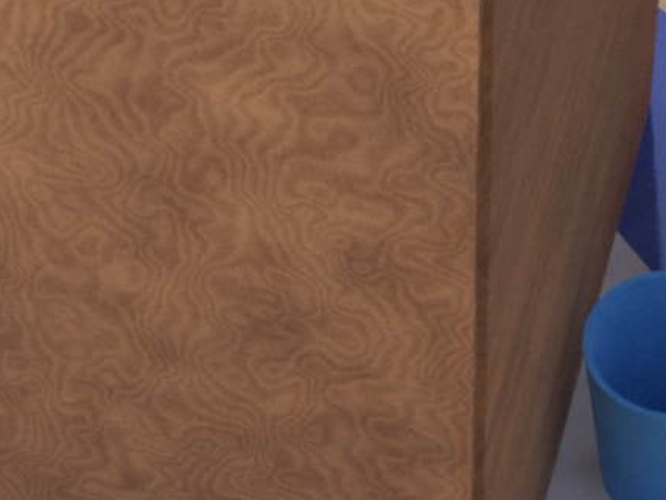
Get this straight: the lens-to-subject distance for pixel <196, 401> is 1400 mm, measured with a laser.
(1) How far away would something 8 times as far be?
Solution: 11200 mm.
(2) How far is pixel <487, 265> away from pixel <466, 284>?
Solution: ~11 mm.
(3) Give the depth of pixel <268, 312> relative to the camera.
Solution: ~1338 mm.
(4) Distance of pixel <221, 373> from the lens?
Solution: ~1379 mm.
